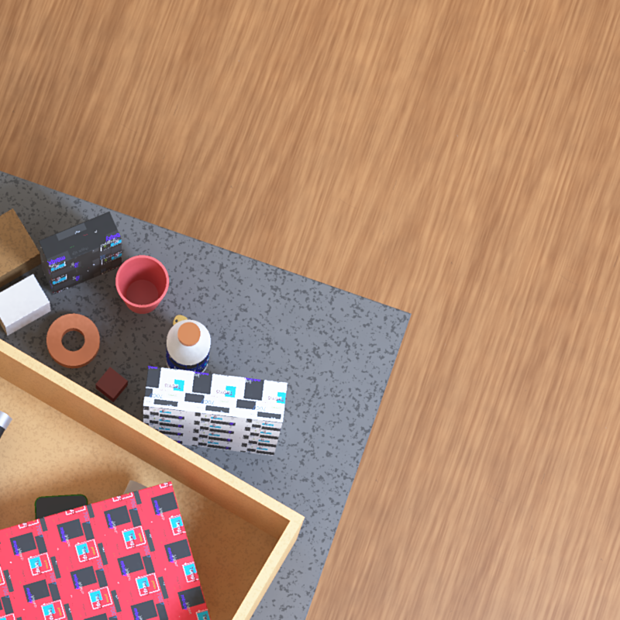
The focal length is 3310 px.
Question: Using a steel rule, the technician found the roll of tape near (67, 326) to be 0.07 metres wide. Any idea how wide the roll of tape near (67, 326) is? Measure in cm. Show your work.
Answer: Actual size: about 7.0 cm (from the question)
Answer: 7.0 cm
